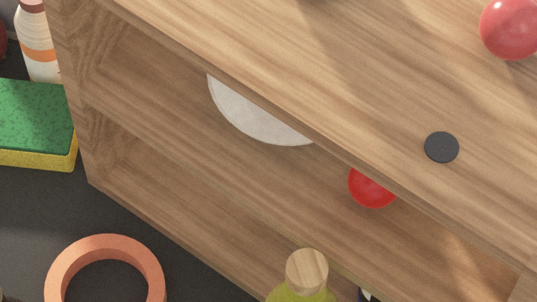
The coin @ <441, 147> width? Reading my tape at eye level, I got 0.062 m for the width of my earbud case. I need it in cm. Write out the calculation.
Depth: about 78.6 cm
Edge pixels: (424, 147), (458, 147)
Size in pixels = 458 - 424 = 34 px
Focal length: about 1280 px
True size = depth * size in pixels / focal length = 78.6 * 34 / 1280 = 2.1 cm
